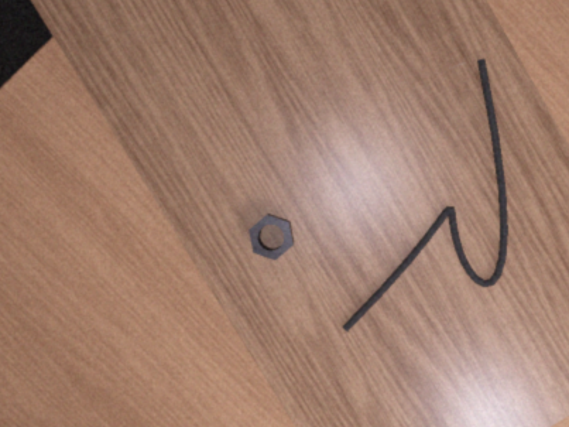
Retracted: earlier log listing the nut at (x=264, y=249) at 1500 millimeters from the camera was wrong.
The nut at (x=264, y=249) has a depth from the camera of 416 millimeters.
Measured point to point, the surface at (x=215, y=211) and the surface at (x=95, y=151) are 108 millimeters apart.
